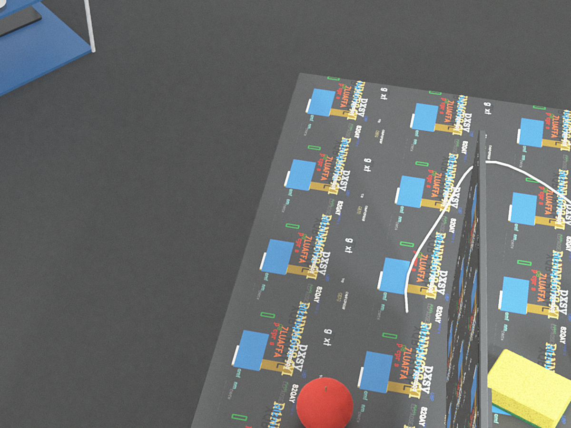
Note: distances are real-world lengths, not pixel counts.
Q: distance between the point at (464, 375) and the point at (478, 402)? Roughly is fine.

Around 0.2 m

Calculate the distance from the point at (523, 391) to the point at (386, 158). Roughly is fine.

Around 0.5 m

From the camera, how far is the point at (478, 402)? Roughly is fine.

Around 1.2 m

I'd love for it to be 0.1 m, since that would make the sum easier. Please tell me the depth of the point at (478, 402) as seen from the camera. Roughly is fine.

Around 1.2 m

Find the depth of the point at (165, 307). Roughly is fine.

Around 2.7 m

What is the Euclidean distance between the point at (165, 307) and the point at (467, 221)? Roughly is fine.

Around 1.3 m

